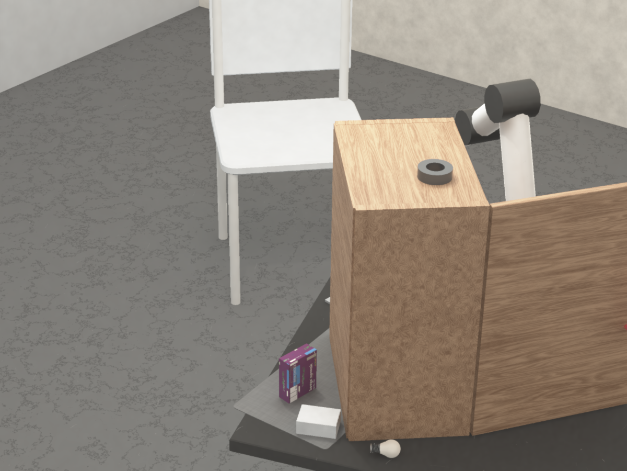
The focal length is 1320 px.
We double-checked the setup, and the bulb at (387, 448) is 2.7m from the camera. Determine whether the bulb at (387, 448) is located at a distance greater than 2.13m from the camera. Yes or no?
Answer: Yes.
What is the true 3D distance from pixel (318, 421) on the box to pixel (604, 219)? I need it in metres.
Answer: Around 0.72m.
